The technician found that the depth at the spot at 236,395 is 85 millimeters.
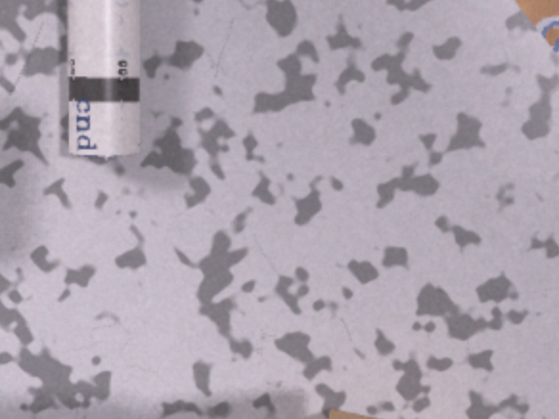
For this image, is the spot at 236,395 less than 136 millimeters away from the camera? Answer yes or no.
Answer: yes
